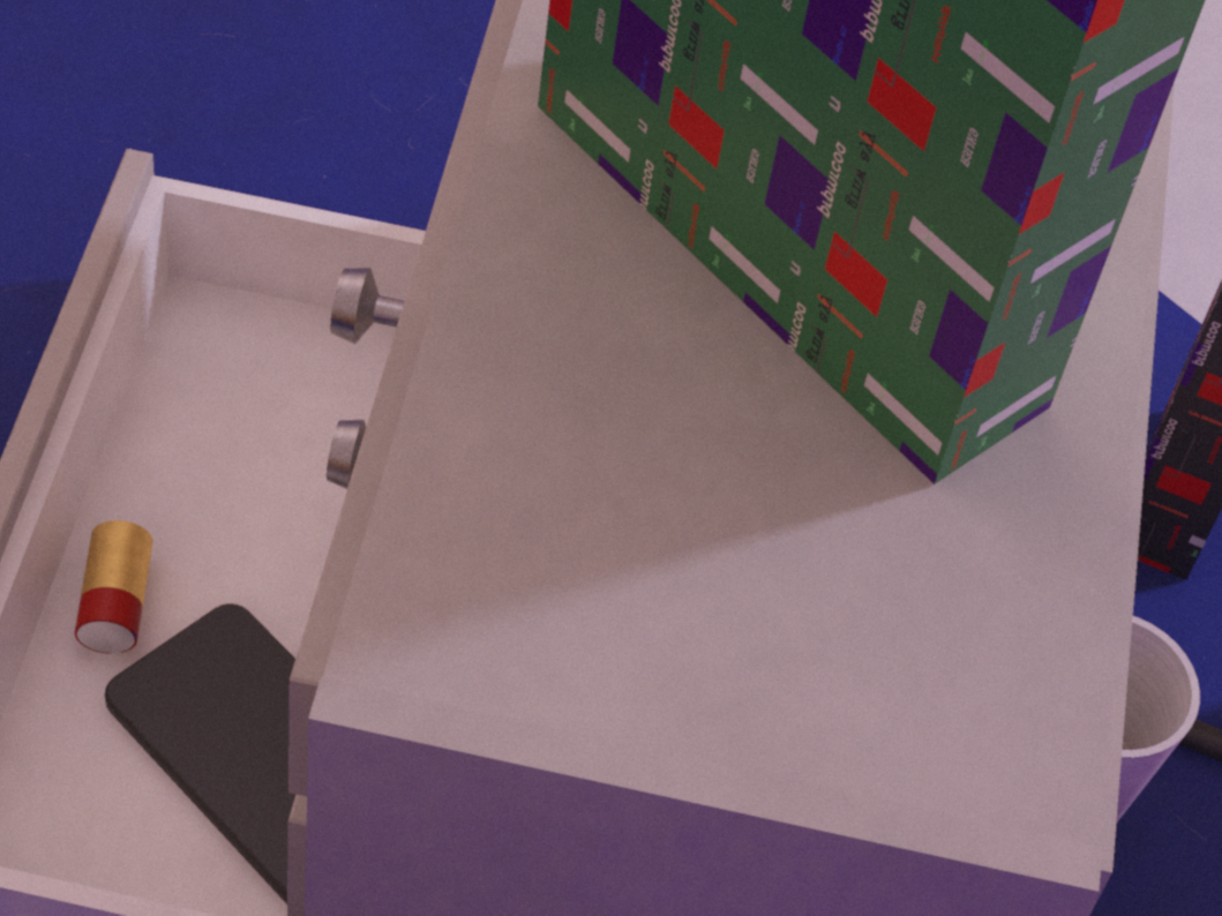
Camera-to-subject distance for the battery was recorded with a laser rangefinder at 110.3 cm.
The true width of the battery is 2.5 cm.
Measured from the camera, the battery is 110.3 cm away.
